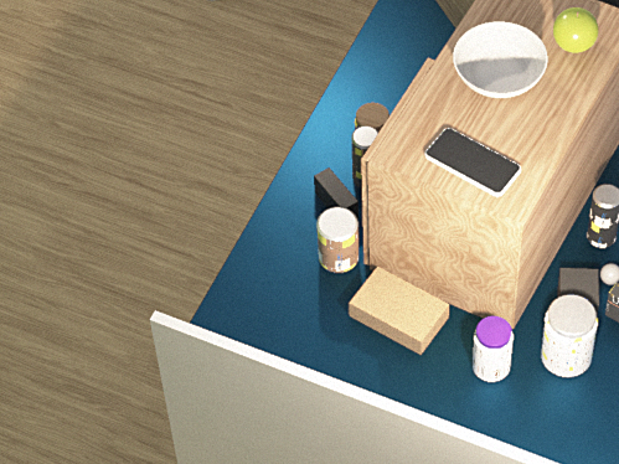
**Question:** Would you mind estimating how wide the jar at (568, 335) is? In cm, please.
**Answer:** 9 centimeters

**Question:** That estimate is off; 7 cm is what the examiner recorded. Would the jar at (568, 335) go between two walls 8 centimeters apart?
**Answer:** yep

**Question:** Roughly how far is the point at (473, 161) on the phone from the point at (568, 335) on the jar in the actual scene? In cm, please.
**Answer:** 27 centimeters

